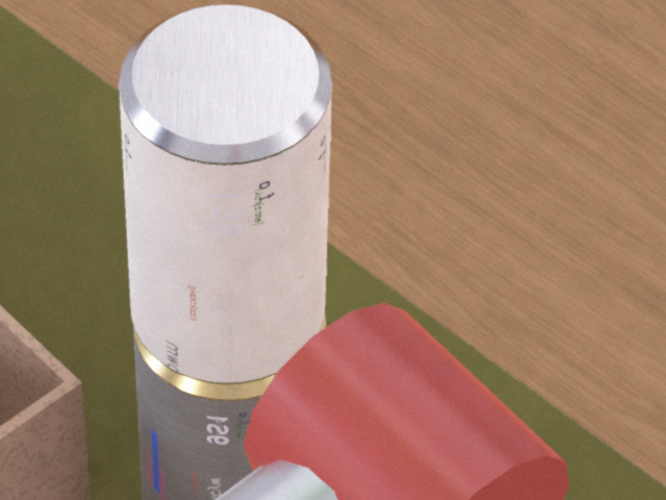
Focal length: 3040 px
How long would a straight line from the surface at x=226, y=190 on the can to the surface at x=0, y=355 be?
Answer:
about 207 mm
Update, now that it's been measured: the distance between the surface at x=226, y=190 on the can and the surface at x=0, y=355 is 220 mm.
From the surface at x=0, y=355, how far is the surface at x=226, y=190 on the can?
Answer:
220 mm
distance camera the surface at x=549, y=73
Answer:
about 2305 mm
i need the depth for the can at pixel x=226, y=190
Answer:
about 994 mm
